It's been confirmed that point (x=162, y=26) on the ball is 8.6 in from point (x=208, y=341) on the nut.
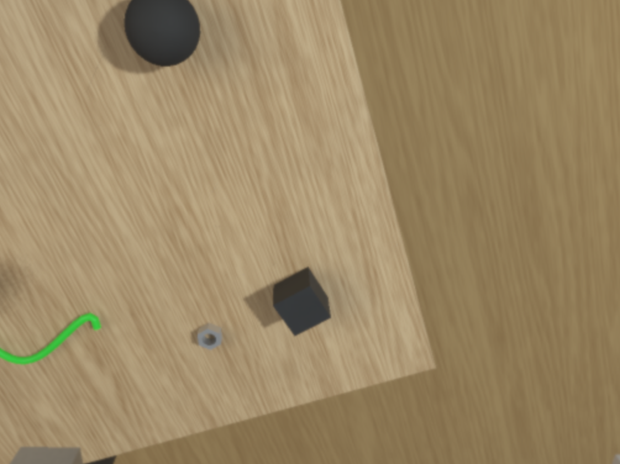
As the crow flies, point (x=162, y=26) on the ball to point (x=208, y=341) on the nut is 8.6 in.
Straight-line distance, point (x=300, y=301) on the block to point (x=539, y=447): 55.8 in.
